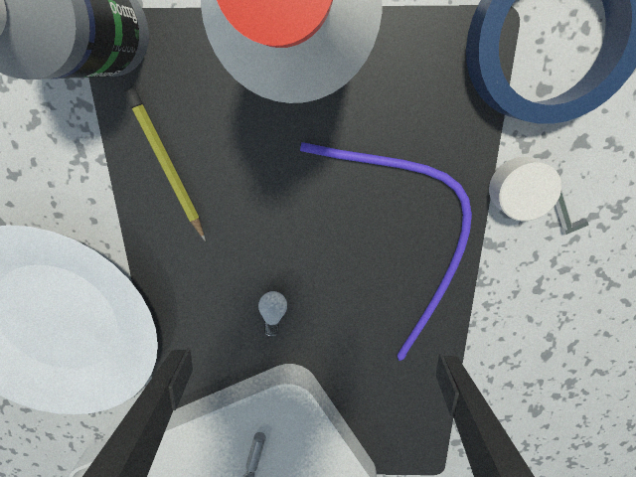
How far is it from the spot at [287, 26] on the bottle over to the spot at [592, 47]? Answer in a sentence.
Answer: The vector from the spot at [287, 26] on the bottle to the spot at [592, 47] has a length of 25.7 centimetres.
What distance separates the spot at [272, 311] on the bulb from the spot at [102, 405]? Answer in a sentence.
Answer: From the spot at [272, 311] on the bulb to the spot at [102, 405] it is 19.3 centimetres.
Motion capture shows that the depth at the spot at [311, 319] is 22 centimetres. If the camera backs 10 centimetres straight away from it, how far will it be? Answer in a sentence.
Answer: It works out to 32 centimetres.
